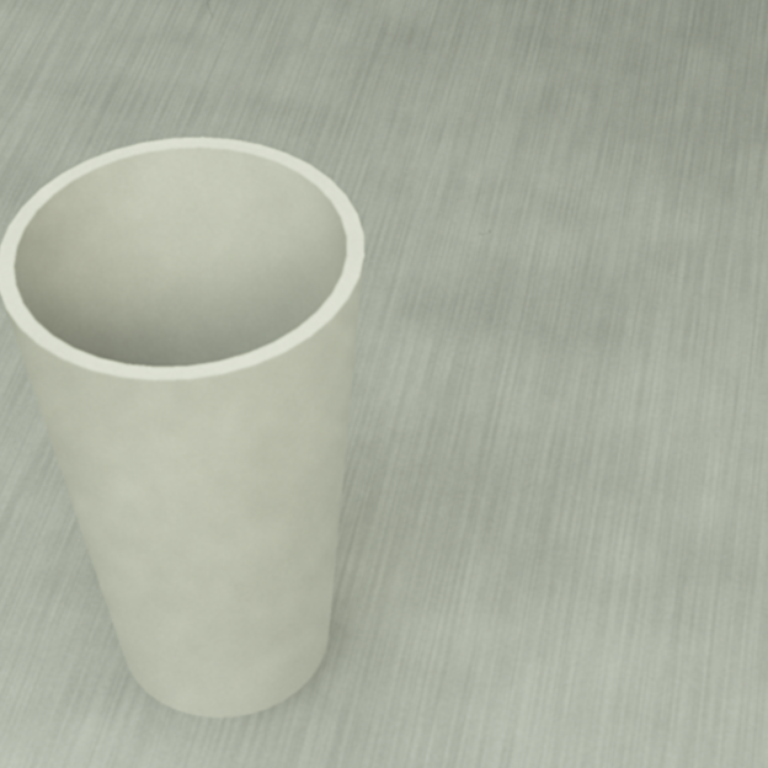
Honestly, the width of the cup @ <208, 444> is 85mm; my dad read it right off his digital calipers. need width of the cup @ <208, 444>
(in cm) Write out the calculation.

True size ≈ 8.5 cm (your figure)
No estimate is needed, so the answer is 8.5 cm.
